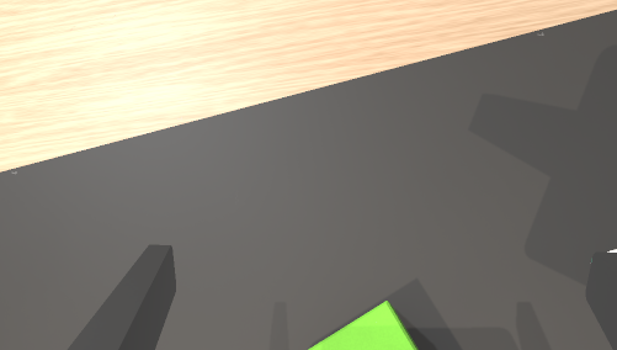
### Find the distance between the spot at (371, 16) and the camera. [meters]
about 0.296 metres

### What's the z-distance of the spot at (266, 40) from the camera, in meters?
about 0.305 metres

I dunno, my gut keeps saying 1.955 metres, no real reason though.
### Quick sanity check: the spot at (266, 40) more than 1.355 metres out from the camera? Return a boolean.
false

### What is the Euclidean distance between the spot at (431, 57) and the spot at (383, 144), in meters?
about 0.047 metres

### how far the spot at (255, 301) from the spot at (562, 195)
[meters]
about 0.133 metres

